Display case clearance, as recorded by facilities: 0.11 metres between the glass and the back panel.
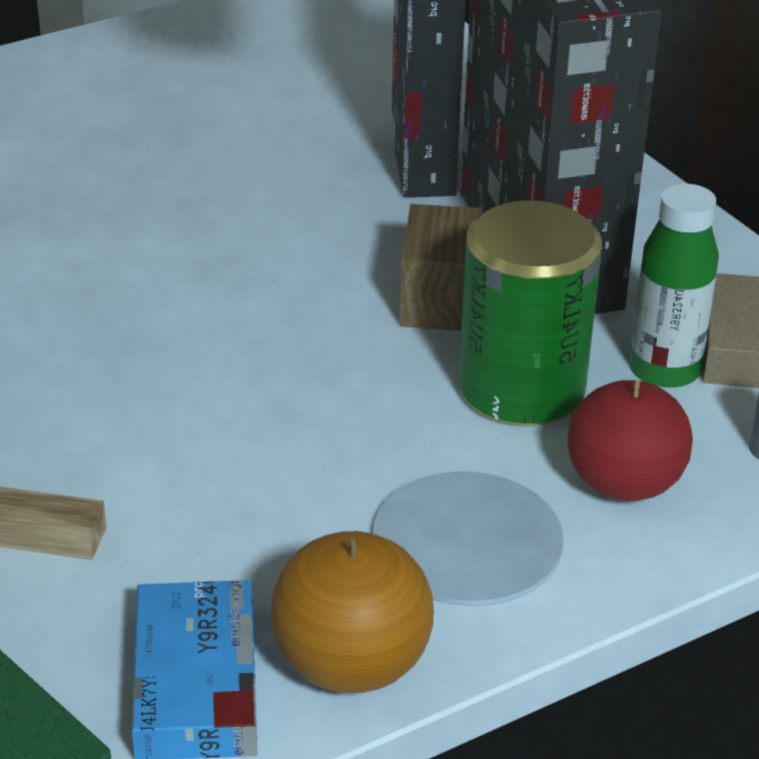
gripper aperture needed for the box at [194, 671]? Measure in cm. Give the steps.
Distance: about 86.0 cm
Endpoints: (134, 672), (254, 668)
Span in the image = sqrt((254 - 134)^2 + (672 - 668)^2) = 120 px
Focal length: about 1810 px
Physical span = distance * span in the image / focal length = 86.0 * 120 / 1810 = 5.7 cm
